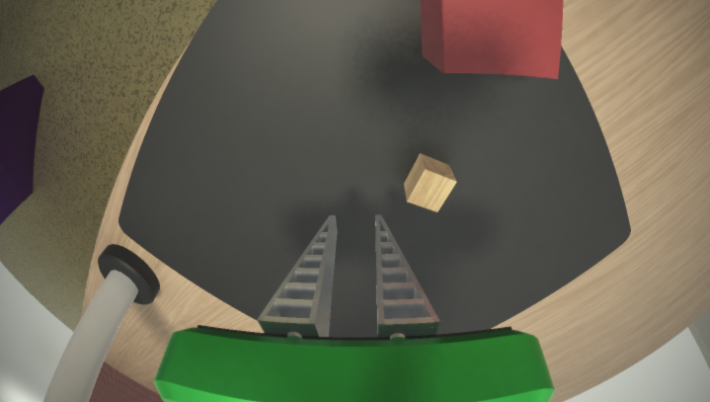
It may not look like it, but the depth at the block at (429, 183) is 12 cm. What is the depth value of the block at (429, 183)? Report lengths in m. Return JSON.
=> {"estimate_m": 0.12}
